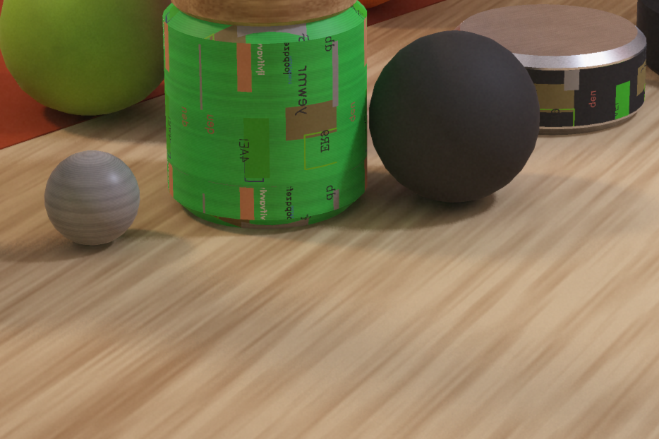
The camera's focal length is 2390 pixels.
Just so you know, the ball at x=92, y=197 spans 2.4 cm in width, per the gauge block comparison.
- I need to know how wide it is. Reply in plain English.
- 2.4 cm
